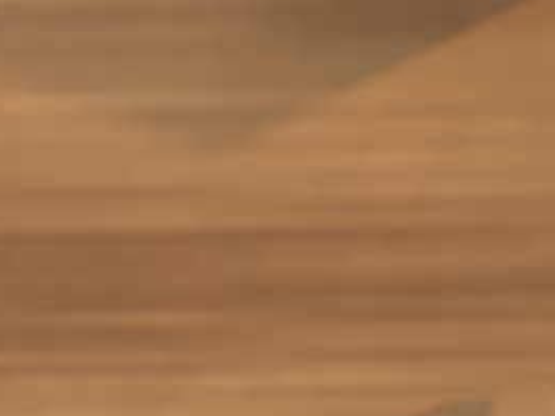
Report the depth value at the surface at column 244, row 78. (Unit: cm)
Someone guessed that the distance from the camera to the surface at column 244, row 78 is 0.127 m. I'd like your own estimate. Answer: Depth: 10.1 centimeters.
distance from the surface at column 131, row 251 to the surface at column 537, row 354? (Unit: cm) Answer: Around 5 centimeters.
